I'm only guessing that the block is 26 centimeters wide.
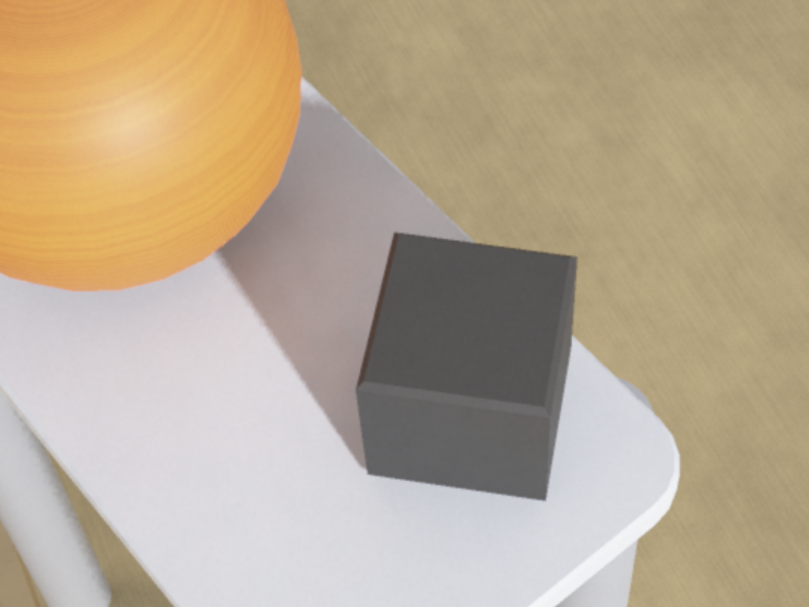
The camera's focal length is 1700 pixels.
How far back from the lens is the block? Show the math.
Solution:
True span ≈ 3.7 cm
Edges: (364, 349), (565, 379)
Span in the image = sqrt((565 - 364)^2 + (379 - 349)^2) = 203 px
Depth = focal length * true span / span in the image = 1700 * 3.7 / 203 = 31.0 cm
